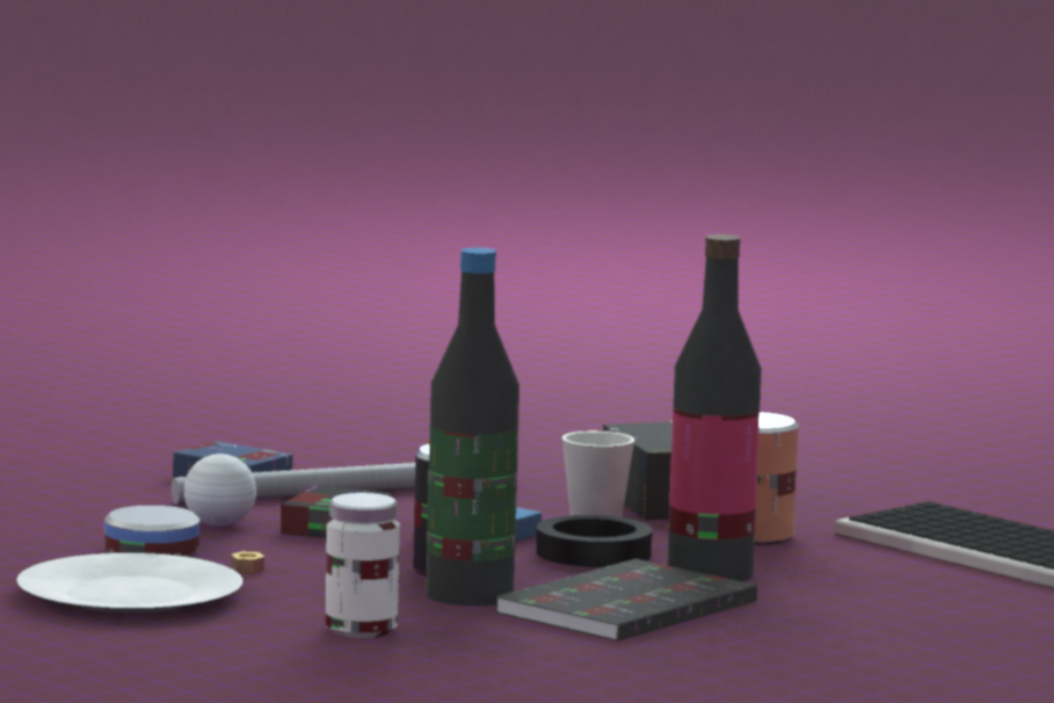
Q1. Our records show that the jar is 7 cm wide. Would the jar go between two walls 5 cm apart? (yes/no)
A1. No

